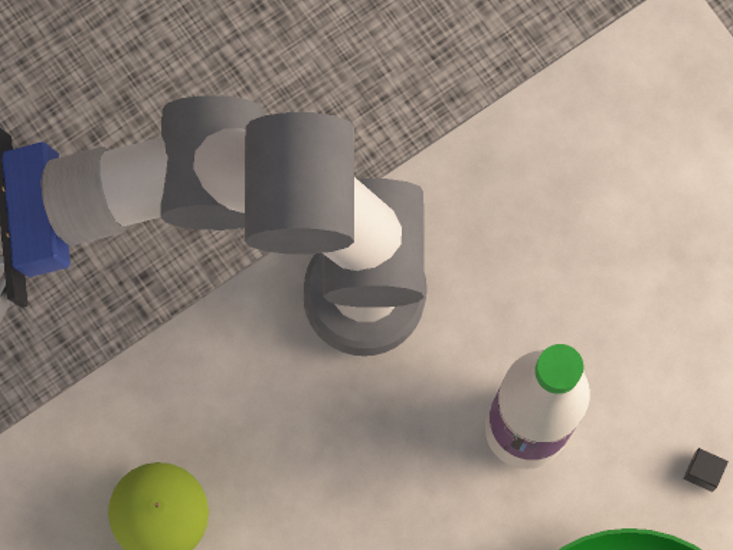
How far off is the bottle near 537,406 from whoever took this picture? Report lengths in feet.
6.2 feet

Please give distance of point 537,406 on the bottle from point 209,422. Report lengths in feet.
0.9 feet

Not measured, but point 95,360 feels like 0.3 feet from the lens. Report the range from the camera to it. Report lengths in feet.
9.6 feet

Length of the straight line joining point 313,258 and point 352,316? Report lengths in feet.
0.2 feet

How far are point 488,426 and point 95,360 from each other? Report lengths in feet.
3.2 feet

